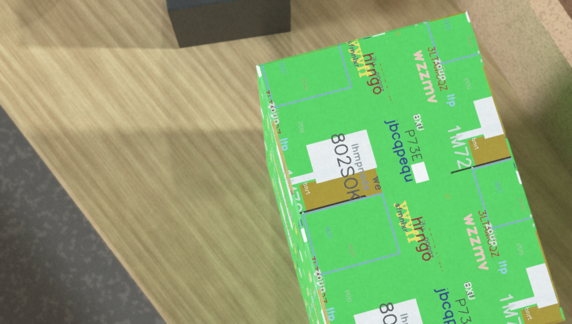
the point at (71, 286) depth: 1408 mm.
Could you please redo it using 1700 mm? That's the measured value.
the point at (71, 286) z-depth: 1700 mm.
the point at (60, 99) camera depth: 606 mm.
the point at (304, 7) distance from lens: 616 mm.
